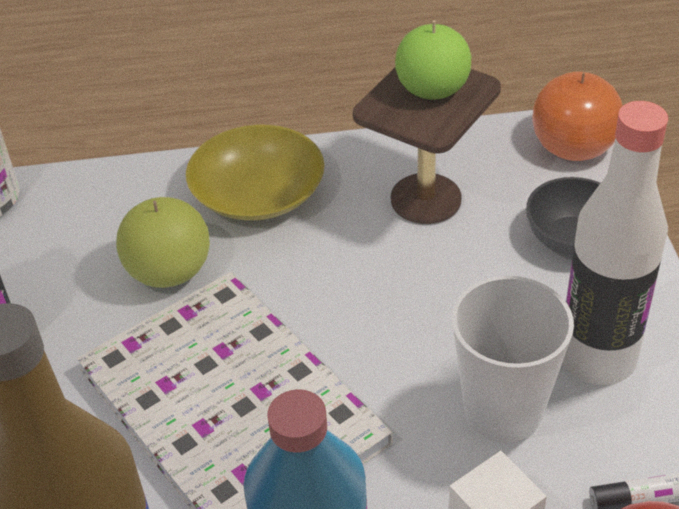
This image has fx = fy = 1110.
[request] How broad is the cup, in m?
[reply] My estimate is 0.074 metres.
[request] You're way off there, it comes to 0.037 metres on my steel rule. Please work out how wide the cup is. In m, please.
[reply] 0.037 metres, as you mentioned.
